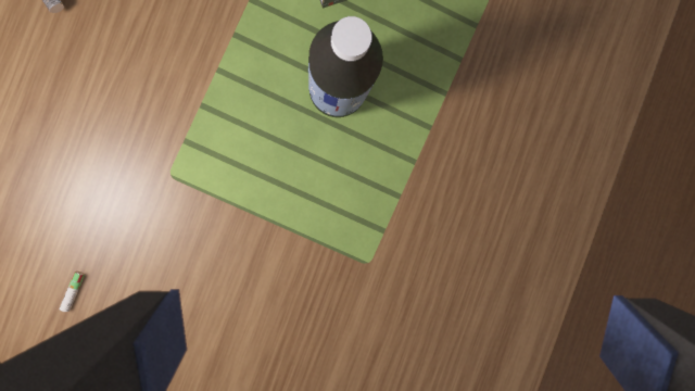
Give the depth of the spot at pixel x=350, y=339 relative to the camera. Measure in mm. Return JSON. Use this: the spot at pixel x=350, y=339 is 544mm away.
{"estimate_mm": 544}
